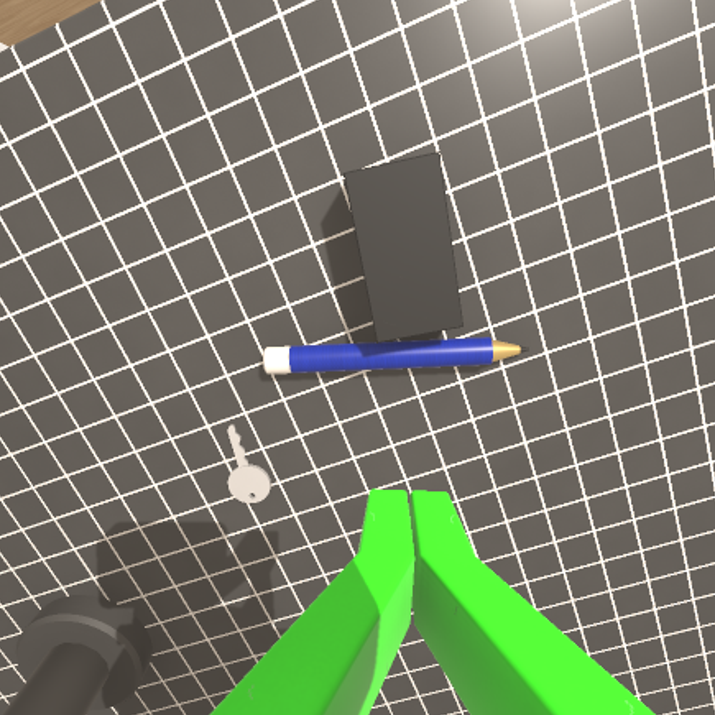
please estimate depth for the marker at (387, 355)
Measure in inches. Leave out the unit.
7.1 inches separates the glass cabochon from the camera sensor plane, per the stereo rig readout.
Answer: 10.2
